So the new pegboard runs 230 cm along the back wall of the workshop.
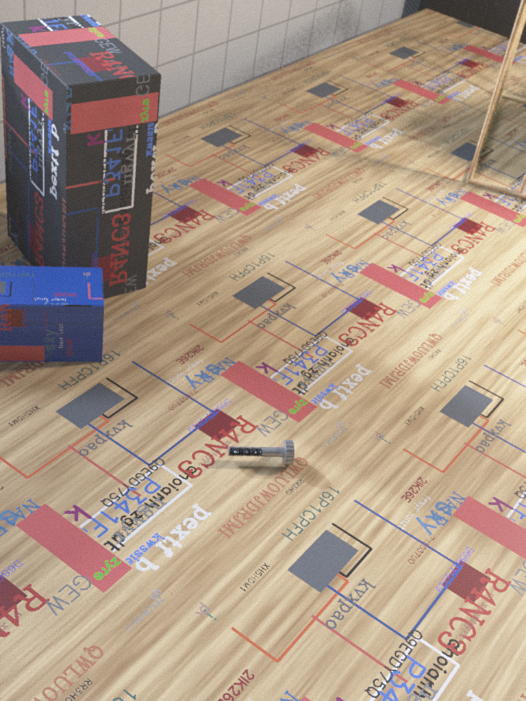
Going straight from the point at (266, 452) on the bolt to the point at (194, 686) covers 15 cm.
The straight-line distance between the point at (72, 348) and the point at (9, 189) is 14.8 cm.
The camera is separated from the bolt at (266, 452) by 54.4 cm.
